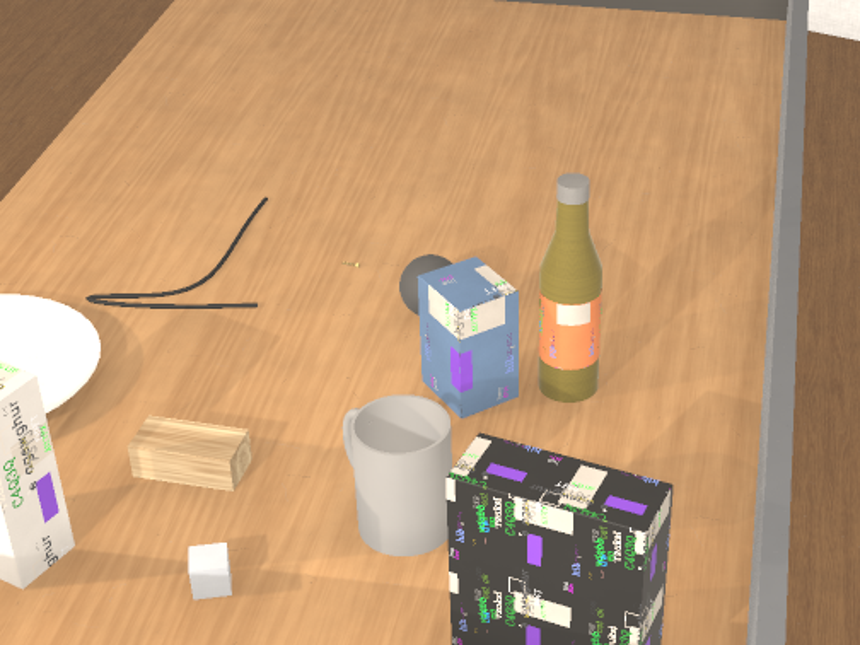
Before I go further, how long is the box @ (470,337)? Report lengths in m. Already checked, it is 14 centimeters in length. Using the given value, 0.14 meters.
